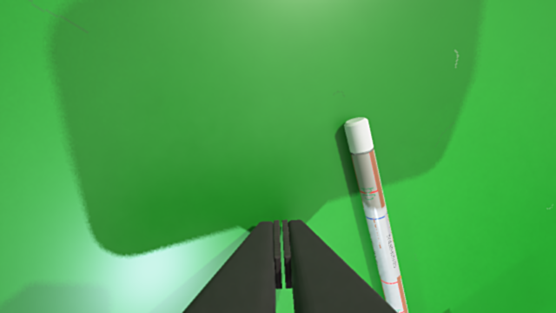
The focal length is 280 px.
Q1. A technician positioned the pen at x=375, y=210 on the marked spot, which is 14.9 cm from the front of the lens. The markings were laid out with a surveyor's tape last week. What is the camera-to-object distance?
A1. 14.9 cm

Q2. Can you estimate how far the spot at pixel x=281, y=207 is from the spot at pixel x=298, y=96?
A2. 5.7 cm

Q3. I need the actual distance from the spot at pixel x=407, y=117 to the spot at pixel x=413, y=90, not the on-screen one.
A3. 1.5 cm

